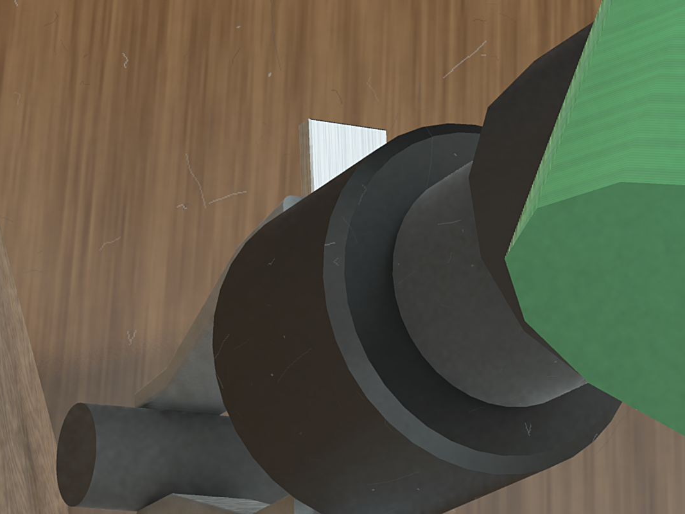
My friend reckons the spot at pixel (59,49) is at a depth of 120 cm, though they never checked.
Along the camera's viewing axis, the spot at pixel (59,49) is 97.2 cm out.
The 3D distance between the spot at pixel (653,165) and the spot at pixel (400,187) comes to 15.3 cm.
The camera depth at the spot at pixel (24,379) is 75.3 cm.
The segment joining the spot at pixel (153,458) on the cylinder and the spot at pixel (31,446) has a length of 4.5 cm.
